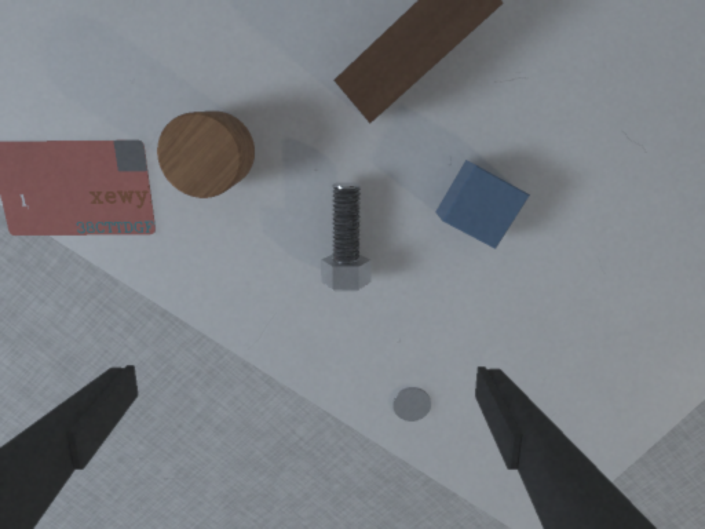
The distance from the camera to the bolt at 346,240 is 27.4 cm.
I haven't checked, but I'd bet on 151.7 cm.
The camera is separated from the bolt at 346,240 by 27.4 cm.
